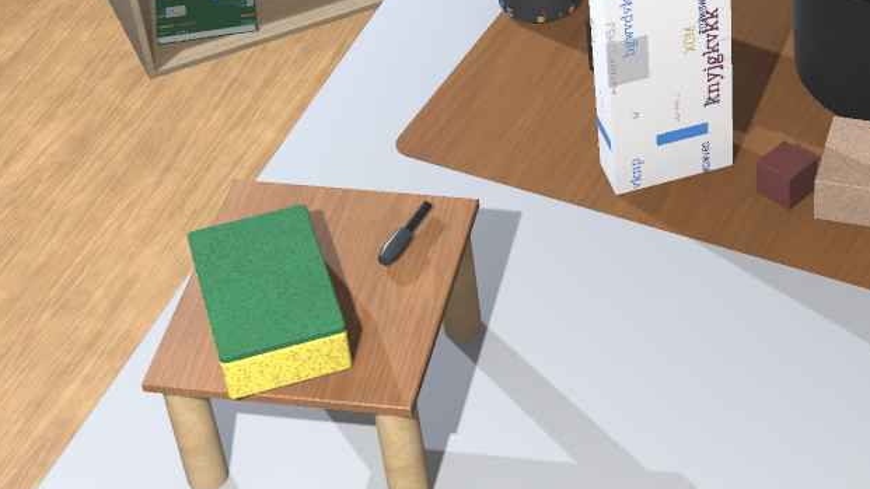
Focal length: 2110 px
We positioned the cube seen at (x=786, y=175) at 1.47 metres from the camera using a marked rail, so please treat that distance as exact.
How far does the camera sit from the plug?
About 1.31 metres.

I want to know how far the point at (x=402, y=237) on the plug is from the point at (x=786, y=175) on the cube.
About 0.29 metres.

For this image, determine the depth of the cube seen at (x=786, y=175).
1.47 metres.

